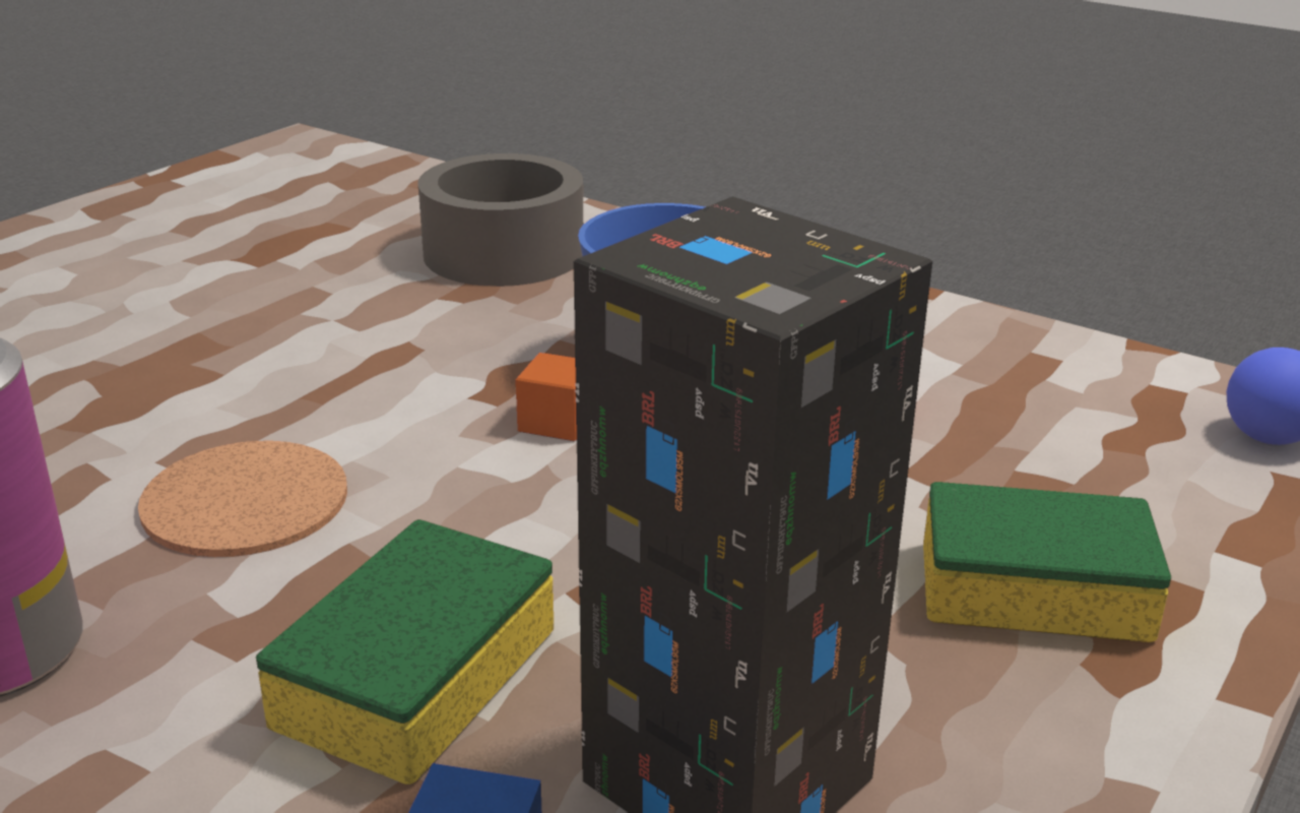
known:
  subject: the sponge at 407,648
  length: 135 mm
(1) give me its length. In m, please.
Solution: 0.135
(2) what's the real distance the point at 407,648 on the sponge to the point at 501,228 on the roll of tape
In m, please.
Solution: 0.506
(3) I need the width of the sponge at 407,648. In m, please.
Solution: 0.093
